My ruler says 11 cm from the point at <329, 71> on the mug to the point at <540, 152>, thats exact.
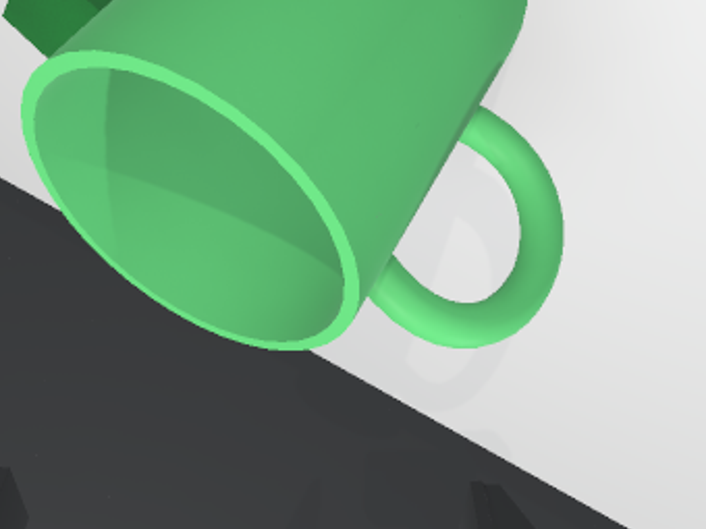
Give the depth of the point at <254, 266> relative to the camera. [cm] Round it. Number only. 19
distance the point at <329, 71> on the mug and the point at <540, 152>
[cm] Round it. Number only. 11
